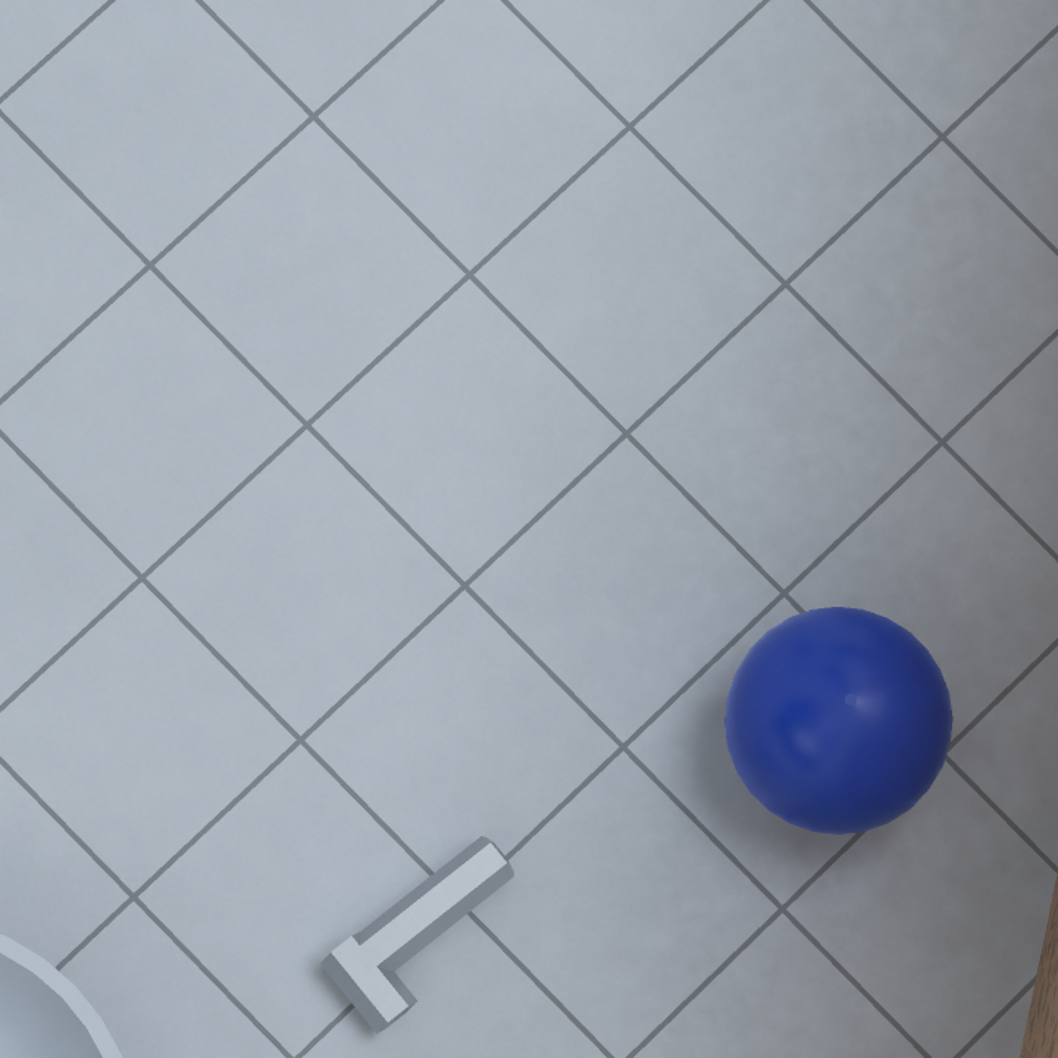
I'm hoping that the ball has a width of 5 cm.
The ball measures 3.9 cm across.
